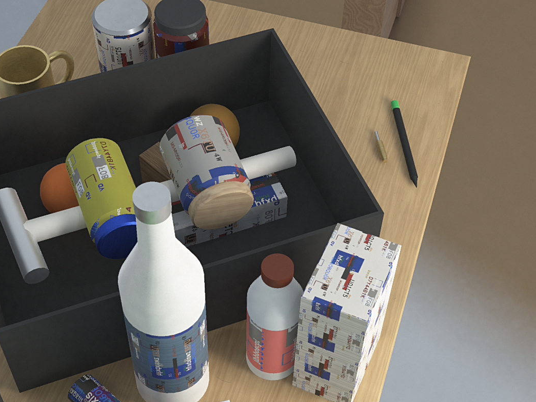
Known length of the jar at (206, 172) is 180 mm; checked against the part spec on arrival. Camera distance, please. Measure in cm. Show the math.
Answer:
Physical span = 18.0 cm (as stated)
Edge pixels: (185, 118), (228, 224)
Apparent span = sqrt((228 - 185)^2 + (224 - 118)^2) = 114 px
Focal length ≈ 940 px
Distance from the camera = focal length * physical span / apparent span = 940 * 18.0 / 114 = 148.4 cm
